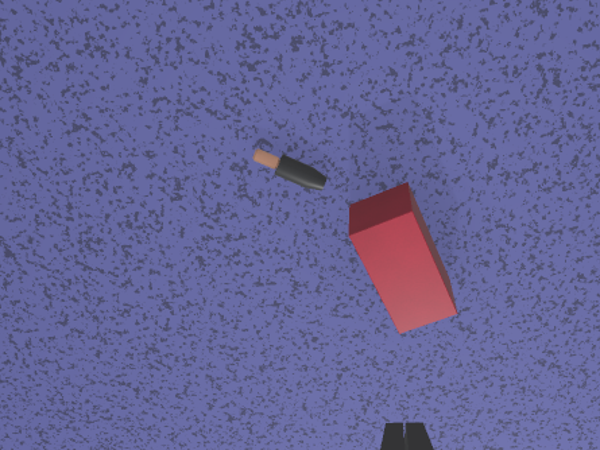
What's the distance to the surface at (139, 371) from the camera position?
It's about 32.8 cm away.
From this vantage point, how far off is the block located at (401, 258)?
About 24.6 cm from the camera.
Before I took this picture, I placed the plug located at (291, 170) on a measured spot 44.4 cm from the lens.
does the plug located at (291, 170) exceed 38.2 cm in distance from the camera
Yes.
